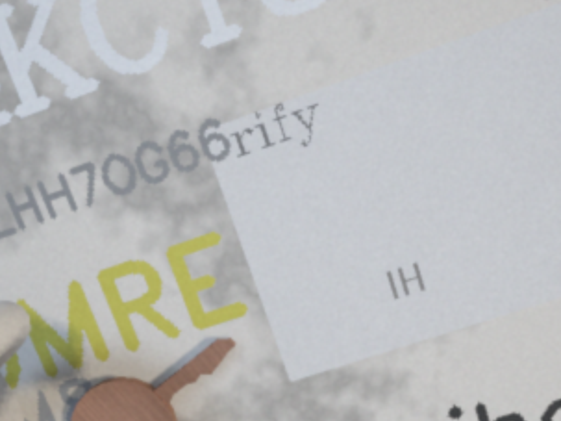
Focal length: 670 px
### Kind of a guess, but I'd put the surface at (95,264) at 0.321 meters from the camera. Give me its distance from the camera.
0.167 meters

